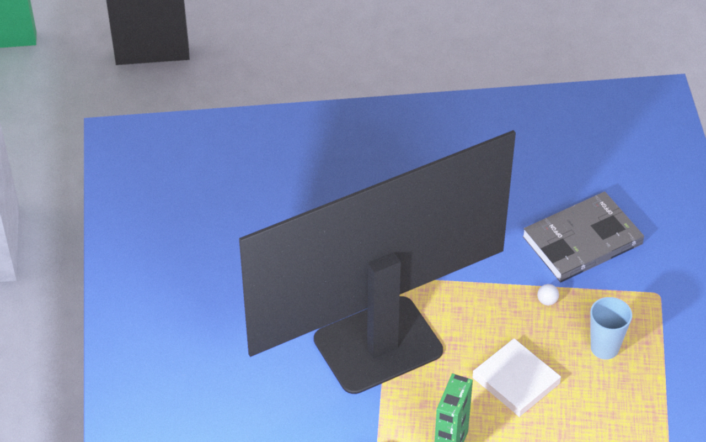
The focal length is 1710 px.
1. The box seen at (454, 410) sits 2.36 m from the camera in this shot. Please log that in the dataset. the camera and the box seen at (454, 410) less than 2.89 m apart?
yes
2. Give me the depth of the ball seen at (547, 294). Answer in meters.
2.62
